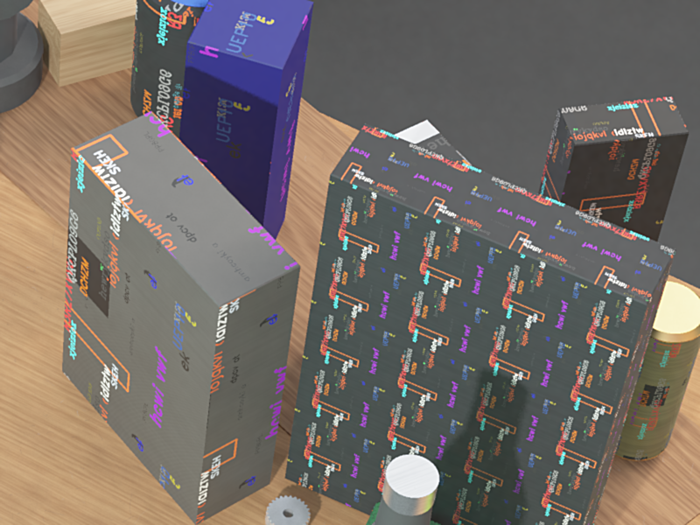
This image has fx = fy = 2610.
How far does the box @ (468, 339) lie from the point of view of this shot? Roughly 157 cm.
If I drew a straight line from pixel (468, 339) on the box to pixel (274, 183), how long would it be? Roughly 28 cm.
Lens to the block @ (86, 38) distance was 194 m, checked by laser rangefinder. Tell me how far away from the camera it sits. About 194 cm, going by the photo. Is 194 m a typo?
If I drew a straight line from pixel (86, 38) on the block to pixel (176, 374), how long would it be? Roughly 39 cm.
